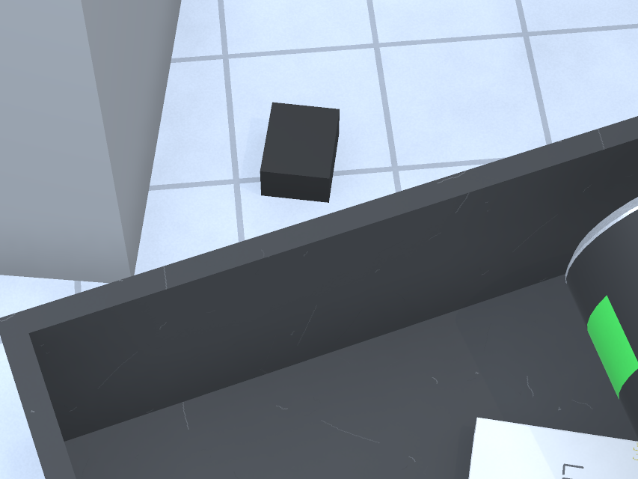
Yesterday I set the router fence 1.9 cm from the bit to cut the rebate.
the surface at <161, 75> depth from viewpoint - 59 cm.
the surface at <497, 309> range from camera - 55 cm.
